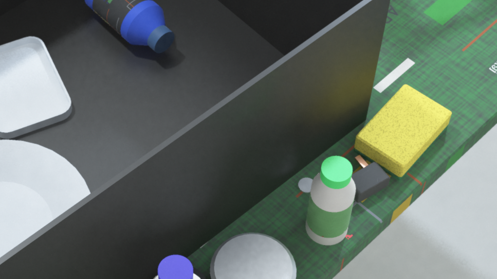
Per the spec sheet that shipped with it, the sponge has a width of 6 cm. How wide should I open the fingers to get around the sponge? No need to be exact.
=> The sponge has a width of 6 cm.
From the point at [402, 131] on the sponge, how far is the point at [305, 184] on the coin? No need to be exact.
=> Going straight from the point at [402, 131] on the sponge to the point at [305, 184] on the coin covers 11 cm.
